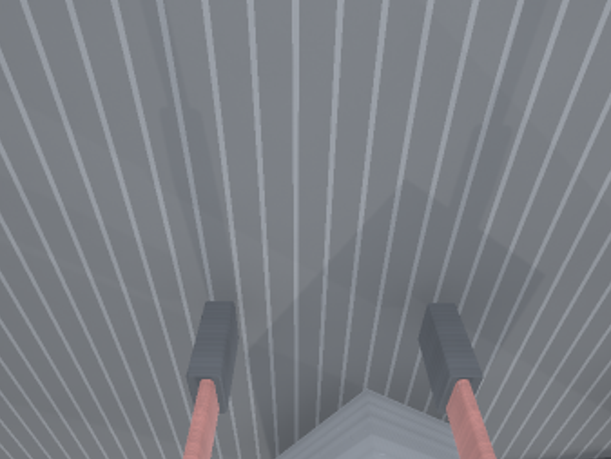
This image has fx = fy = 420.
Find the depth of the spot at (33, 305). The camera is 0.15 m from the spot at (33, 305).
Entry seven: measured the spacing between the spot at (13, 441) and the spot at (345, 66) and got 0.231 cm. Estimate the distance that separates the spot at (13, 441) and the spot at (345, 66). Roughly 0.231 m. The 0.231 cm figure must have the wrong number or unit.
